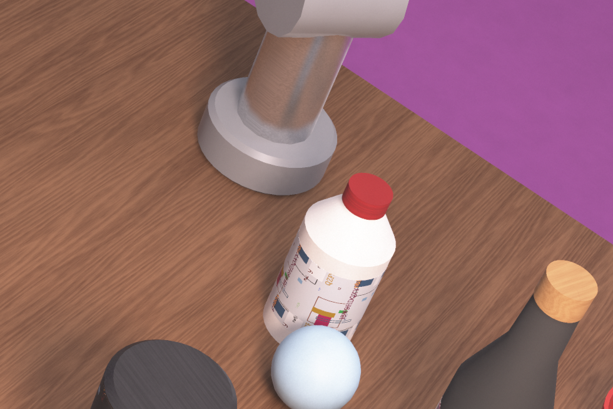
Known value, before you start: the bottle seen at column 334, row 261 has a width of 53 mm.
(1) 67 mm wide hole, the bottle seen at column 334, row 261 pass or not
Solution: Yes.
